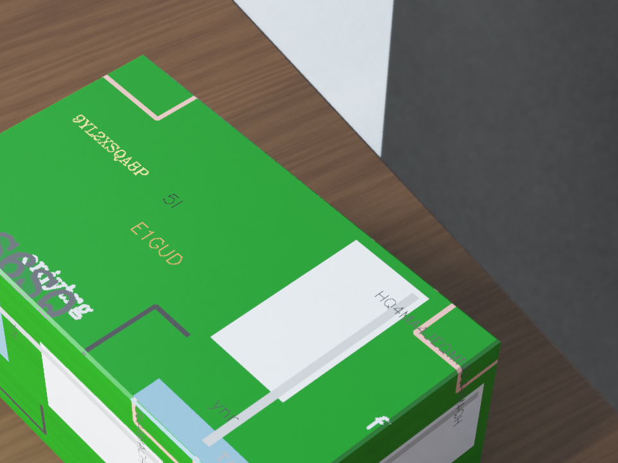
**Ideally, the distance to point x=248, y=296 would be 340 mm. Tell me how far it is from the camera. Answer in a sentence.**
It's 431 mm away.

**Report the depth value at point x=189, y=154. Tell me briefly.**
Depth: 464 mm.

